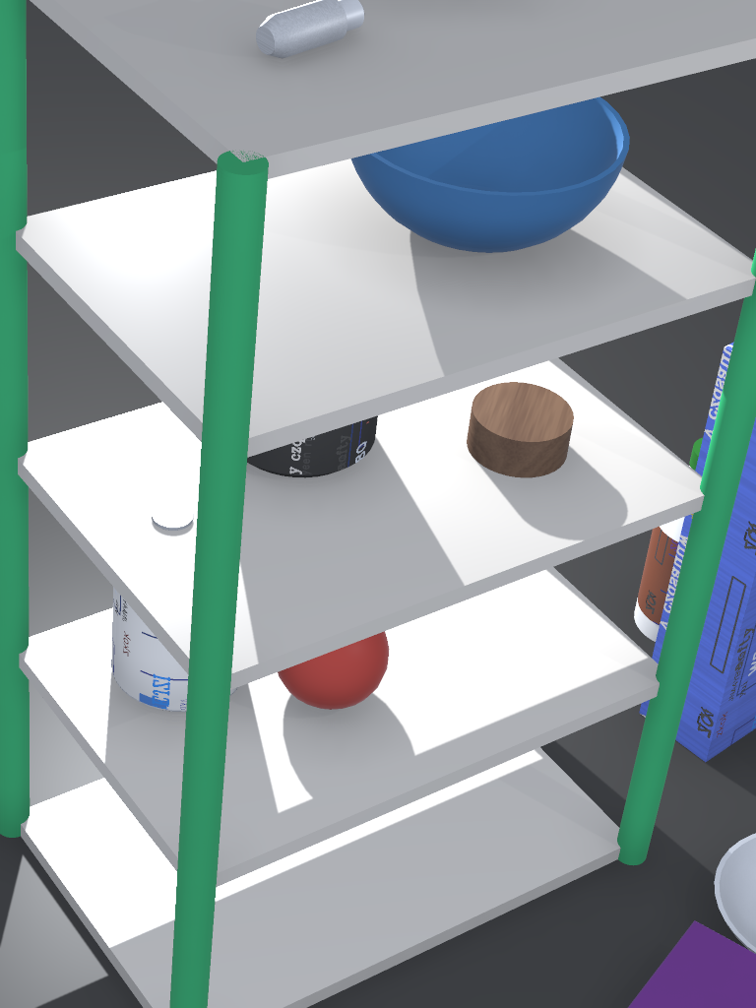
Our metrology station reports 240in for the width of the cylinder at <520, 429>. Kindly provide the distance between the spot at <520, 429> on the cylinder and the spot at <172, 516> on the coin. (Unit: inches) 7.5in.
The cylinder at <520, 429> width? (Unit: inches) That 240in doesn't fit this picture. I'd estimate 2.1in.
